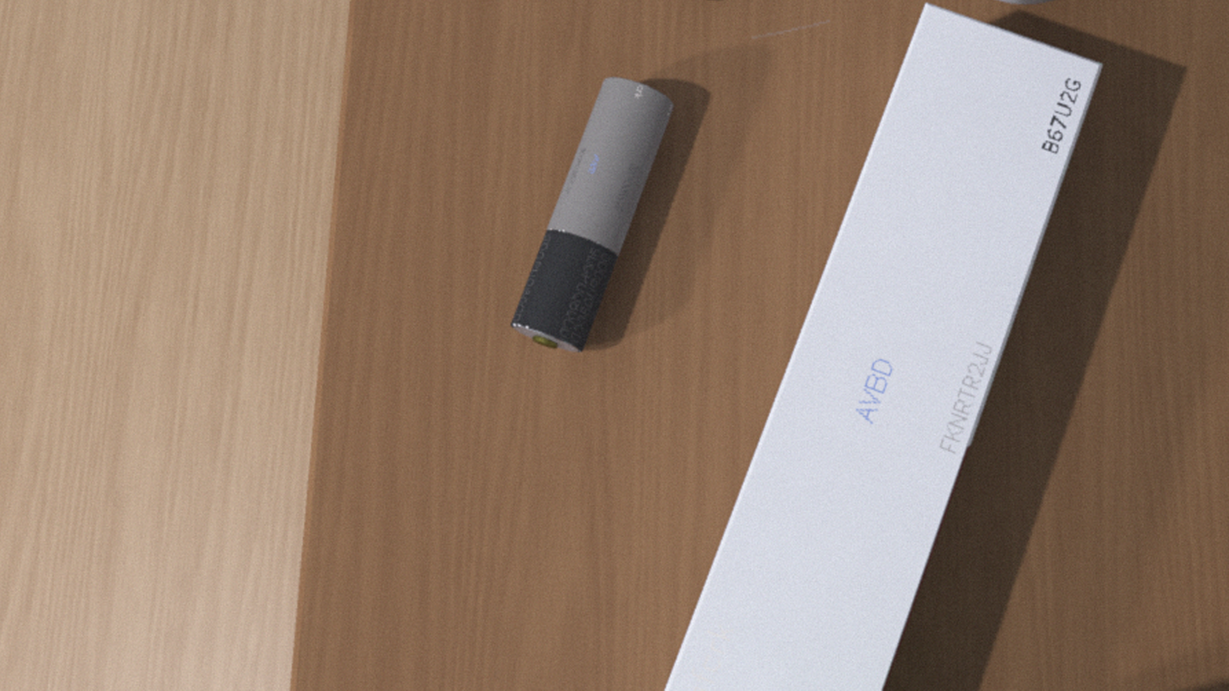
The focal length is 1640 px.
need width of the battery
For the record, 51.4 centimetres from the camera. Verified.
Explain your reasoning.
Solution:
Distance from the camera ≈ 51.4 cm (your figure)
Endpoints: (558, 201), (628, 228)
Size in pixels = √((628 - 558)² + (228 - 201)²) = 75 px
Physical size = distance from the camera · size in pixels / focal length = 51.4 · 75 / 1640 = 2.4 cm
